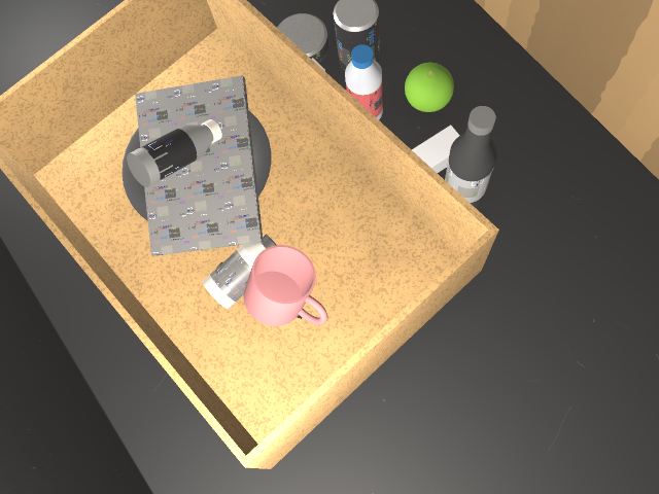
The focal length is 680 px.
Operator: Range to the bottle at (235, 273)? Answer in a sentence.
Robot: Relative to the camera, the bottle at (235, 273) sits at a depth of 93.6 cm.
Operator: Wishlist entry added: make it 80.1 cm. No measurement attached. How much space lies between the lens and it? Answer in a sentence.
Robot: The bottle at (235, 273) sits 93.6 cm from the camera.
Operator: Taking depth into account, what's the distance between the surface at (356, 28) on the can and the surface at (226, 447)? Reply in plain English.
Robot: Straight-line distance, the surface at (356, 28) on the can to the surface at (226, 447): 61.4 cm.
